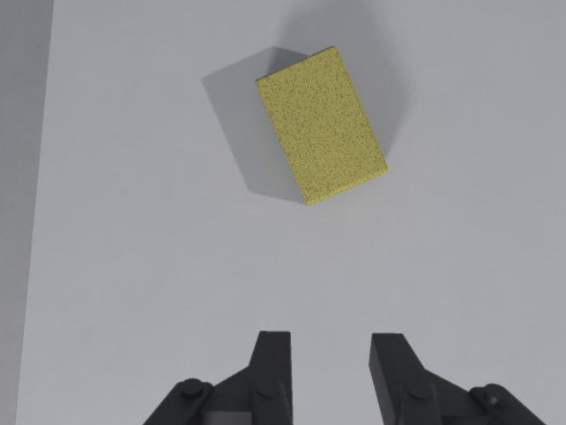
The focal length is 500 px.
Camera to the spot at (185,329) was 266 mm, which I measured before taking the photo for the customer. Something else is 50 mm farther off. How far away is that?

Going by the figure you gave, it's 316 mm.

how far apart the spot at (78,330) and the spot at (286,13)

Taking depth into account, the spot at (78,330) and the spot at (286,13) are 204 mm apart.

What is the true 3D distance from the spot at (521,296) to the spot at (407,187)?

The distance from the spot at (521,296) to the spot at (407,187) is 81 mm.

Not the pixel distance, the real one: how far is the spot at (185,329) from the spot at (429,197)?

Straight-line distance, the spot at (185,329) to the spot at (429,197): 147 mm.

